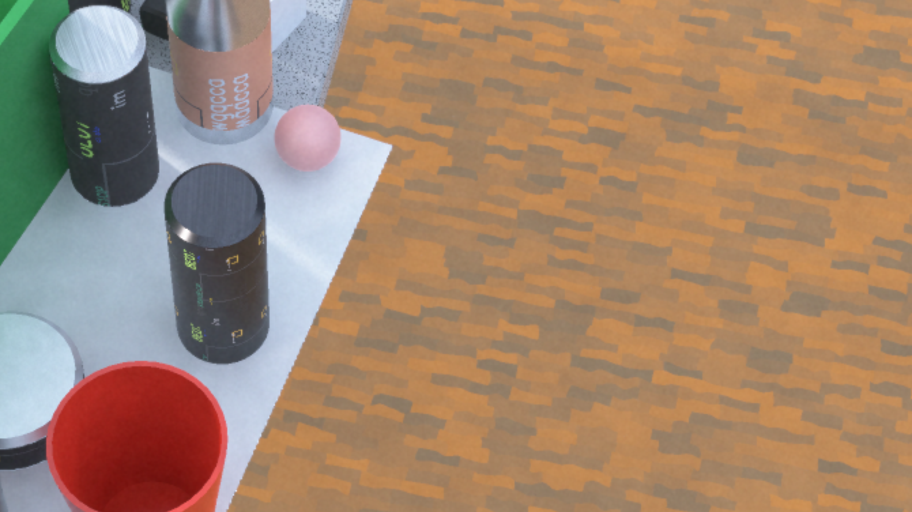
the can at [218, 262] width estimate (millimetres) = 50
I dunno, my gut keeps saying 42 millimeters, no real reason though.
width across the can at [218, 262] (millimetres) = 50
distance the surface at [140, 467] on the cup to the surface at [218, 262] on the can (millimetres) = 128
